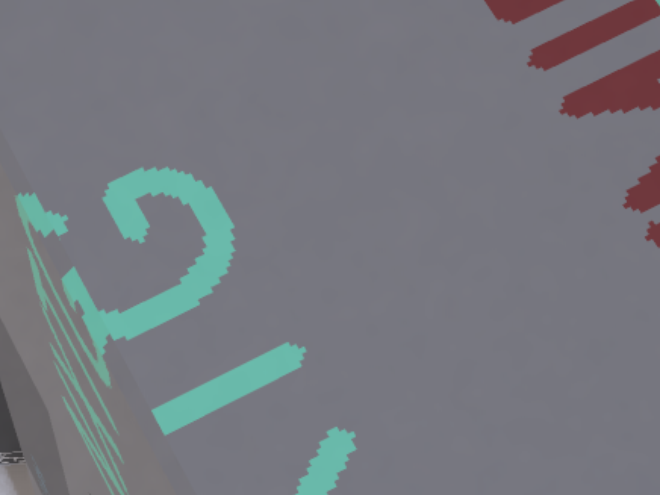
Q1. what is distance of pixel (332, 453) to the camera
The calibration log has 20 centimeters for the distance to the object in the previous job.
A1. 10.5 centimeters

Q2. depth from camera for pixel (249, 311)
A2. 10.8 centimeters

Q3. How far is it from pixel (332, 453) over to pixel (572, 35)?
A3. 2.8 centimeters

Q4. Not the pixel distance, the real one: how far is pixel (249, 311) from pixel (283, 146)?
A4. 1 centimeter

